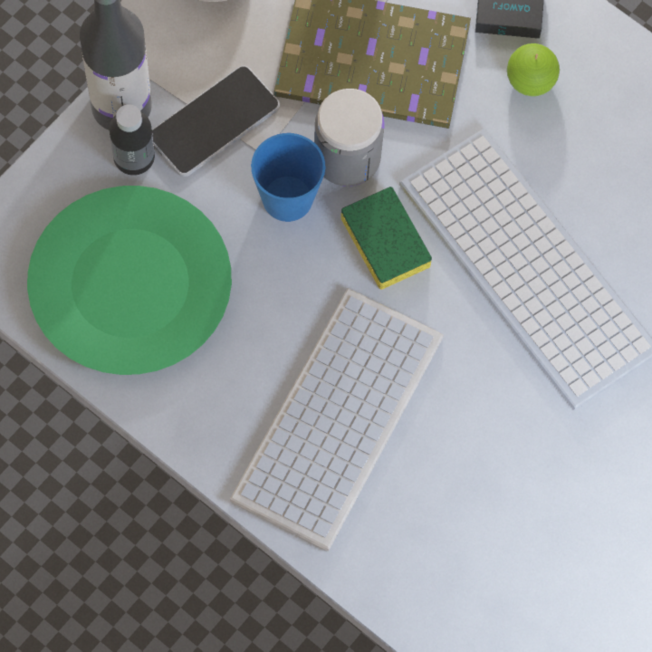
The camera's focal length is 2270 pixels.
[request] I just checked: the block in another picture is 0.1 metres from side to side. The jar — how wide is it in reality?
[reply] About 0.08 metres
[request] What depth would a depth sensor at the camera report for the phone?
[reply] About 2.83 metres
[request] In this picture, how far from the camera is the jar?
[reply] About 2.71 metres
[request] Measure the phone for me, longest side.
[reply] About 0.16 metres
